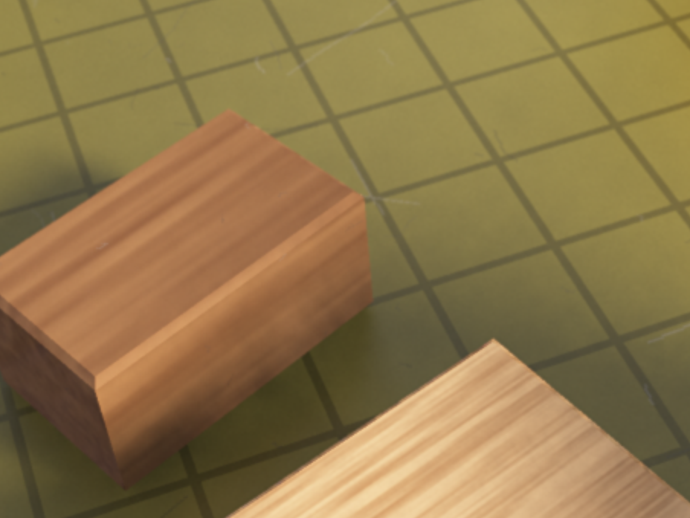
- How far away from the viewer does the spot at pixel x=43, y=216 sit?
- 30.5 centimetres
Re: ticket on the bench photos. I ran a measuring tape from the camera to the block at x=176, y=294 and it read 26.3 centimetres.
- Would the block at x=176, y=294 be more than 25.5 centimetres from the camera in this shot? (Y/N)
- Y
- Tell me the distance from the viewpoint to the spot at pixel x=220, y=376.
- 27.4 centimetres
